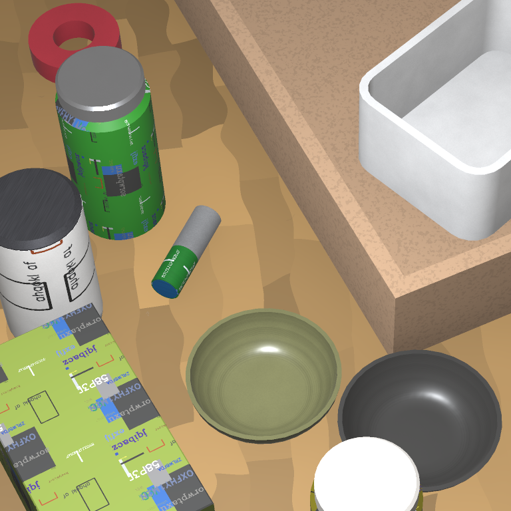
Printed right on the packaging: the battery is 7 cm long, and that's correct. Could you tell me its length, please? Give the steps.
True size = 7.0 cm (from the question)
Answer: 7.0 cm
